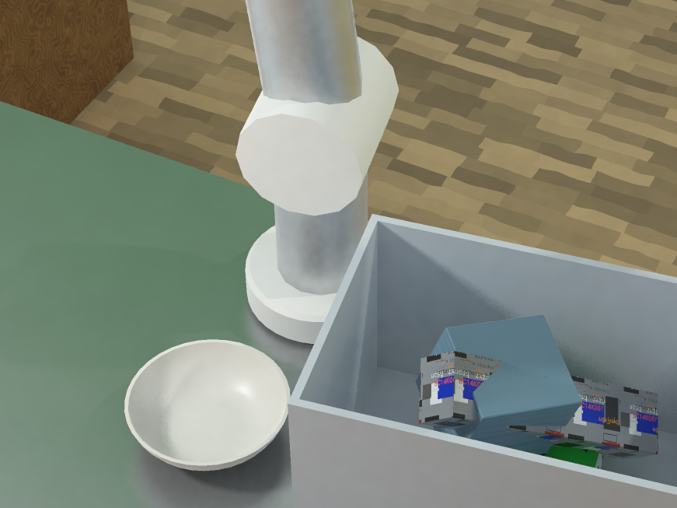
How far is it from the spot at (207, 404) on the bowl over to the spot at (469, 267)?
About 25.1 cm.

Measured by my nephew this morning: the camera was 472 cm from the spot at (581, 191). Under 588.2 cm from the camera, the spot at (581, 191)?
Yes.

